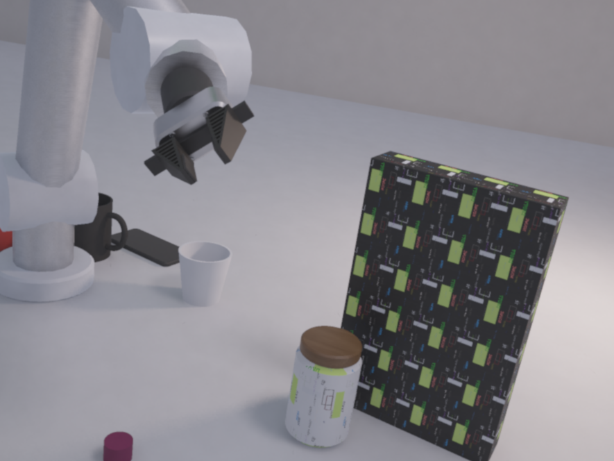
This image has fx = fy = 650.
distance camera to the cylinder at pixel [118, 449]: 628 millimeters
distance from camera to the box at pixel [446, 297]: 684 millimeters
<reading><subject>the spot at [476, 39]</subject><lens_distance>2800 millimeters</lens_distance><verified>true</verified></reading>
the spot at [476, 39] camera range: 2800 millimeters
